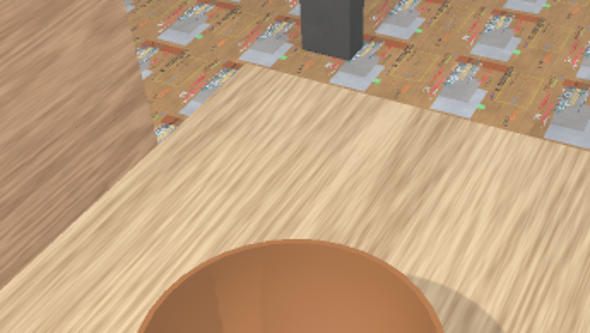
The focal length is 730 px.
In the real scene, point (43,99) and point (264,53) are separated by 138.7 centimetres, point to point.
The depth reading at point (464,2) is 210.8 centimetres.
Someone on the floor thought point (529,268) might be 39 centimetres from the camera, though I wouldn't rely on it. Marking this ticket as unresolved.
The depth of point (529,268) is 41 centimetres.
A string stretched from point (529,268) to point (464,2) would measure 180.6 centimetres.
